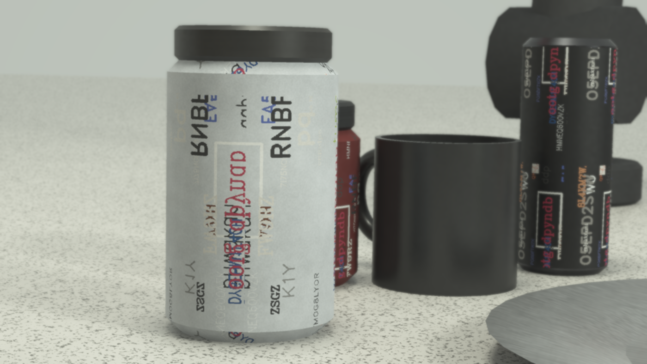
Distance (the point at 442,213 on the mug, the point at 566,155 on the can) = 4 inches
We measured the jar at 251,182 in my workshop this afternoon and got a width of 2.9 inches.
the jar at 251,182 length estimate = 5.2 inches
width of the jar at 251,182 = 2.9 inches
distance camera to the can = 27.7 inches
